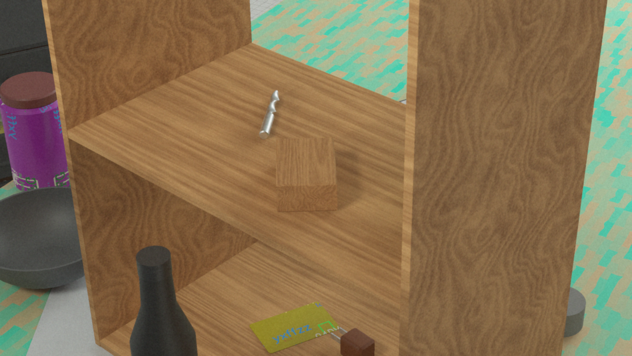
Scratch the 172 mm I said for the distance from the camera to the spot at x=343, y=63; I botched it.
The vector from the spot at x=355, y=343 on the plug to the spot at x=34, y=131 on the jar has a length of 520 mm.
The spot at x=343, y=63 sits 1800 mm from the camera.
